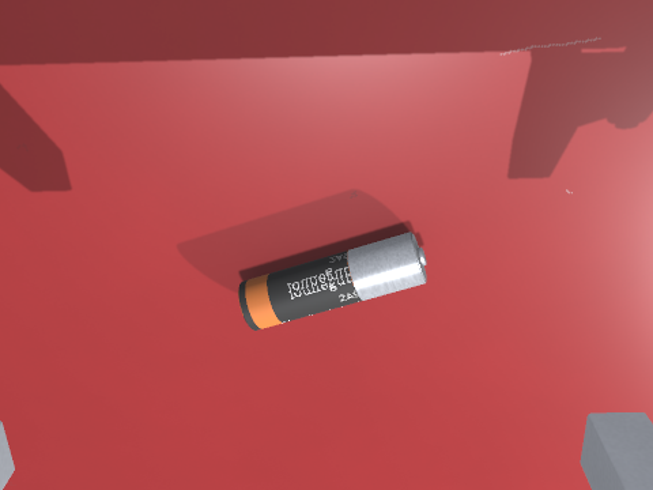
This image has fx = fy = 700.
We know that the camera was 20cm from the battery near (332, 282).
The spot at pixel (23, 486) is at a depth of 28.4cm.
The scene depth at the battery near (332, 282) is 20cm.
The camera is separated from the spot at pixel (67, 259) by 21.3cm.
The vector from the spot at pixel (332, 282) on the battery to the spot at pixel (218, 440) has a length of 10.1cm.
